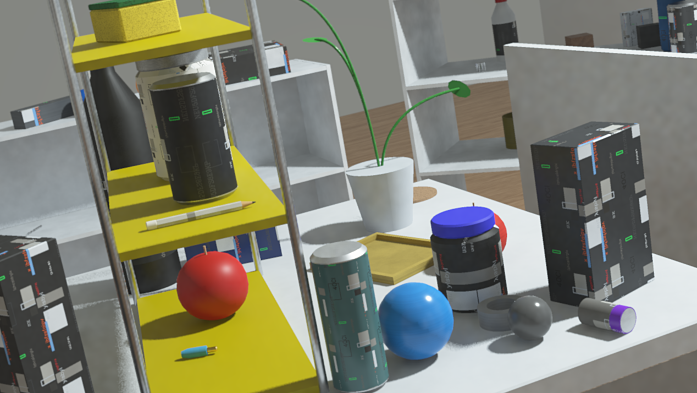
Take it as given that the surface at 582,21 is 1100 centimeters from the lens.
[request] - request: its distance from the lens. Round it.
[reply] 1100 centimeters
